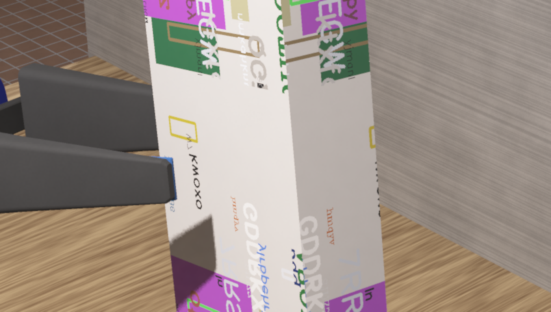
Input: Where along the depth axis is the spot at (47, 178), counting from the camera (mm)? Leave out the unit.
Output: 554
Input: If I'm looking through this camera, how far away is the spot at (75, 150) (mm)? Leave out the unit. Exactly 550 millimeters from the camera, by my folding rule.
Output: 550
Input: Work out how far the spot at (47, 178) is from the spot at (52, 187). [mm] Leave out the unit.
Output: 4
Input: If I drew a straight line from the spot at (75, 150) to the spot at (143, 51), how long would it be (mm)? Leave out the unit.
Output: 924
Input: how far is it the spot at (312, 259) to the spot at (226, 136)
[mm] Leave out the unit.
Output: 55
